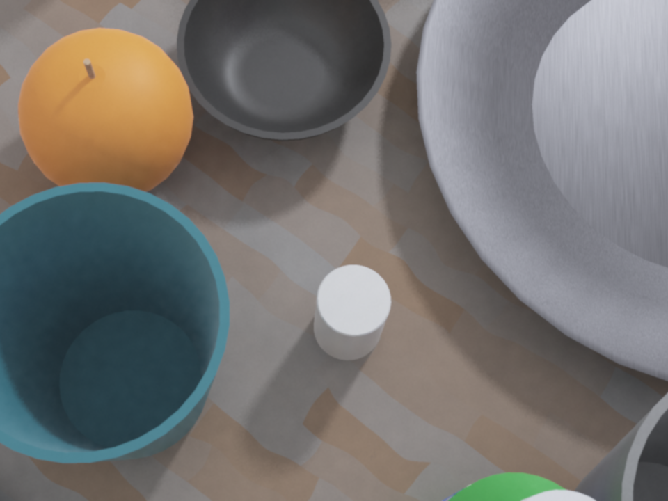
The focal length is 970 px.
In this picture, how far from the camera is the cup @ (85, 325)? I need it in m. 0.378 meters.
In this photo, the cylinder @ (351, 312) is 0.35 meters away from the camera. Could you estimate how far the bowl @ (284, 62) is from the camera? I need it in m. 0.423 meters.
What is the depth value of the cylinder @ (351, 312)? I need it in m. 0.35 meters.
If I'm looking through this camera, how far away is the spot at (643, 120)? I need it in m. 0.421 meters.
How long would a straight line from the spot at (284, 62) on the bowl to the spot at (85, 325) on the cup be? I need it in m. 0.142 meters.
